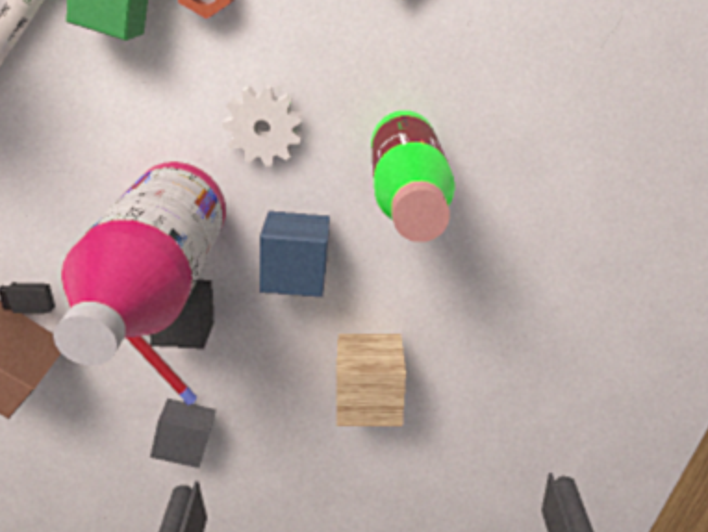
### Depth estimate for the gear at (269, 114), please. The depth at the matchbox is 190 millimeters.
roughly 412 millimeters

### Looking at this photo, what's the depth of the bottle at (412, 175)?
roughly 324 millimeters

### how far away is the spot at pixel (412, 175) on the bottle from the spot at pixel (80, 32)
roughly 249 millimeters

